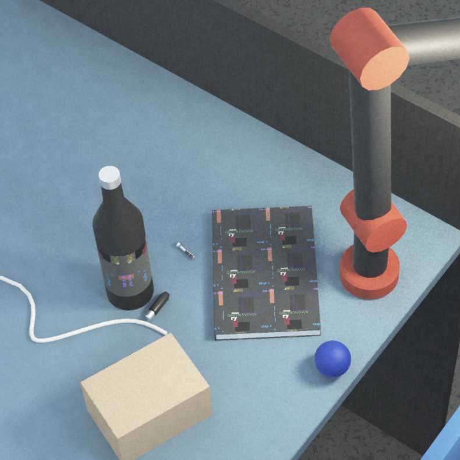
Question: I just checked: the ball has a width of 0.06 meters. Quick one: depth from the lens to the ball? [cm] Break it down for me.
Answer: Actual size = 6.0 cm (as stated)
Edges: (314, 359), (351, 359)
Size in the image = 351 - 314 = 37 px
Focal length: about 1380 px
Distance from the camera = focal length * actual size / size in the image = 1380 * 6.0 / 37 = 223.8 cm
